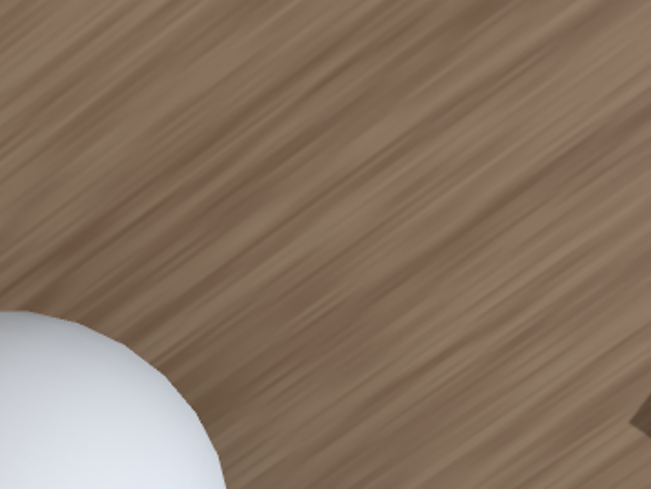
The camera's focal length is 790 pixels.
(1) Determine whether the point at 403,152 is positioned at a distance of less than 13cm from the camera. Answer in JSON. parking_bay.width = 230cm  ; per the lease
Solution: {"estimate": true}
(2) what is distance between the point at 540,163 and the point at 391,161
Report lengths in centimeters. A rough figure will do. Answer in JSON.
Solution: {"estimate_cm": 2}
